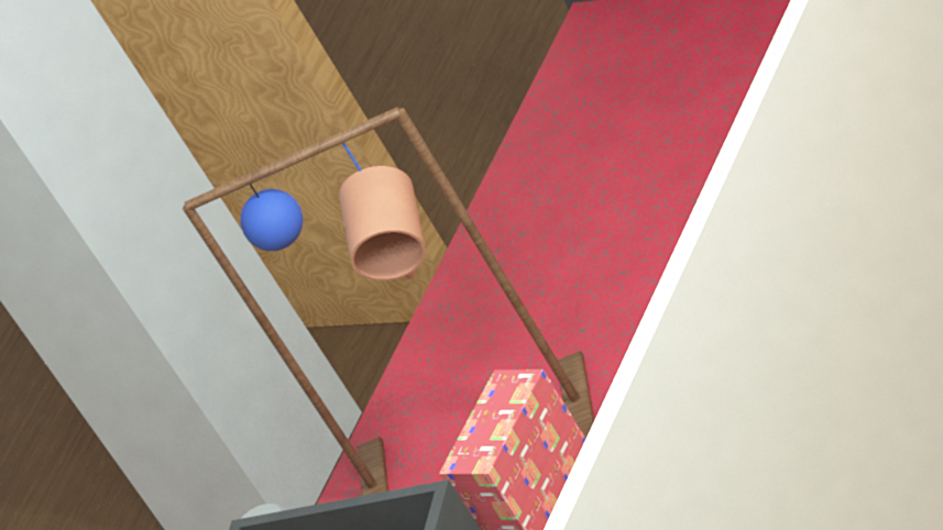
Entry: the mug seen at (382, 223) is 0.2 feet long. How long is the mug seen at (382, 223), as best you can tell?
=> 0.2 feet.
